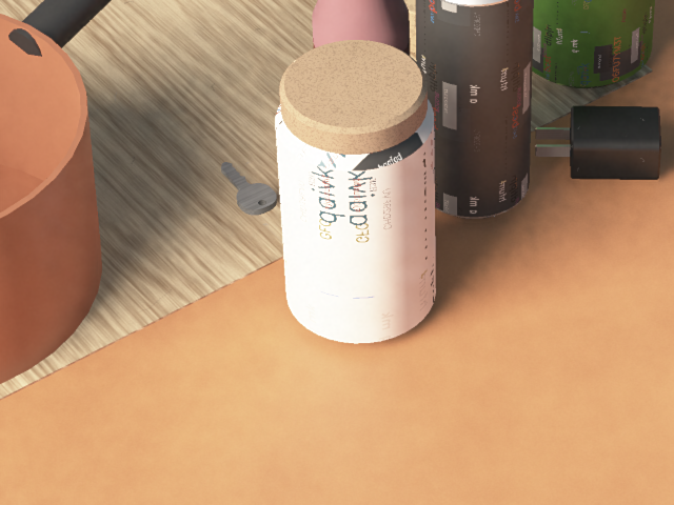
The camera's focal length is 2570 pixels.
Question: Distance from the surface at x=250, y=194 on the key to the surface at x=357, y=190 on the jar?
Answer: Straight-line distance, the surface at x=357, y=190 on the jar to the surface at x=250, y=194 on the key: 14.9 centimetres.

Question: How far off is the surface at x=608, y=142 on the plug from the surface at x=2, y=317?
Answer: The surface at x=608, y=142 on the plug and the surface at x=2, y=317 are 30.1 centimetres apart.

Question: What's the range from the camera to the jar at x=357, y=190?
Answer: Relative to the camera, the jar at x=357, y=190 sits at a depth of 108.4 centimetres.

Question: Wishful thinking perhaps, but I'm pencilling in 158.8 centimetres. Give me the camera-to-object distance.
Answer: Along the camera's viewing axis, the jar at x=357, y=190 is 108.4 centimetres out.

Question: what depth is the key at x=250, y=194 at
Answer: The key at x=250, y=194 has a depth from the camera of 122.4 centimetres.

